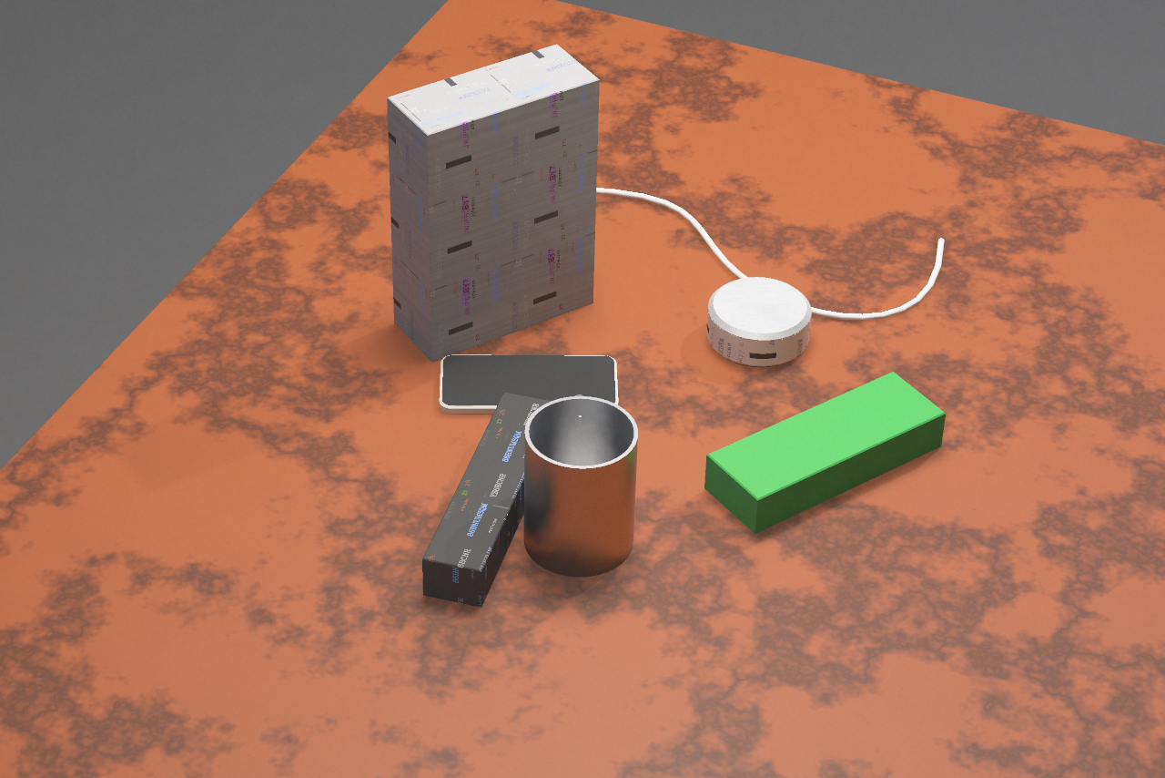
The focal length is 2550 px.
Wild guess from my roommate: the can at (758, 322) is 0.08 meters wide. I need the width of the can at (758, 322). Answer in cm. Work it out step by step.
Distance ≈ 207.5 cm
Opposite edges: (707, 317), (809, 326)
Size in pixels = sqrt((809 - 707)^2 + (326 - 317)^2) = 102 px
Real size = distance * size in pixels / focal length = 207.5 * 102 / 2550 = 8.3 cm
